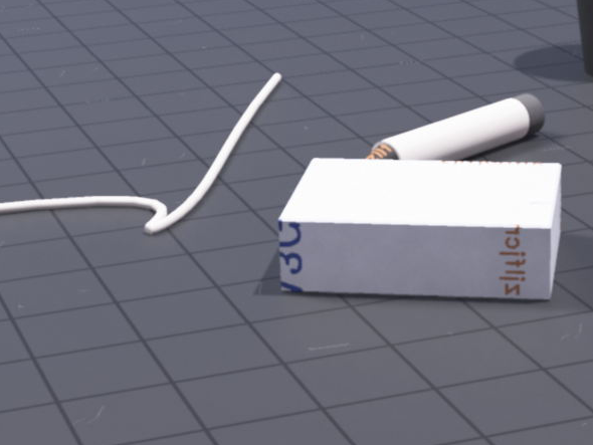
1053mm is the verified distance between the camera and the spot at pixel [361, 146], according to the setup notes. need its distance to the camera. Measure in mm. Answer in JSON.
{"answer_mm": 1053}
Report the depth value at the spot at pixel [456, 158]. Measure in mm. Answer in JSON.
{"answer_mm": 1011}
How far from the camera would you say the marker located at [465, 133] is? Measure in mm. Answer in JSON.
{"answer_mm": 1011}
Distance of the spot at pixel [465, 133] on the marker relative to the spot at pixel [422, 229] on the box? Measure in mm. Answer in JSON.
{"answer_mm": 193}
